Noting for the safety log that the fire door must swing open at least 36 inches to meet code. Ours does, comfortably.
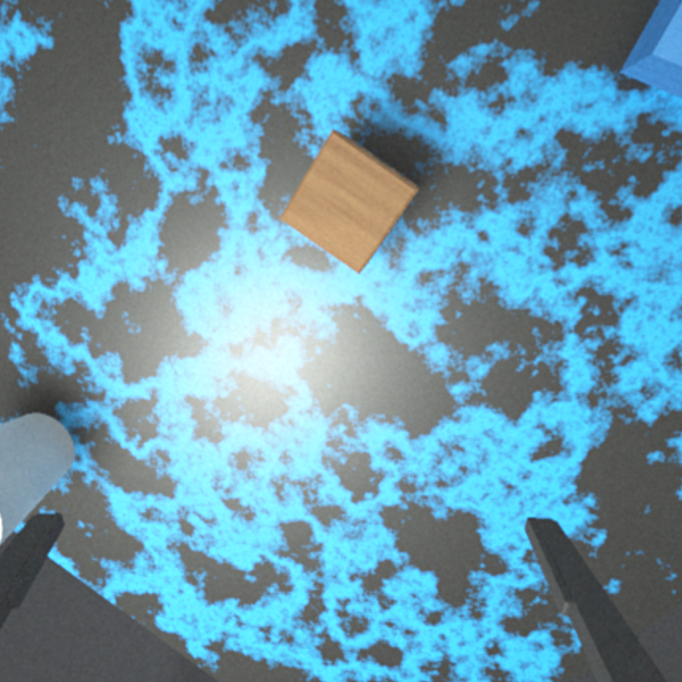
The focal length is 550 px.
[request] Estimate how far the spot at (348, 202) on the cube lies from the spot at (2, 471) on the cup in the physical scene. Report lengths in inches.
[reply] Around 10.4 inches
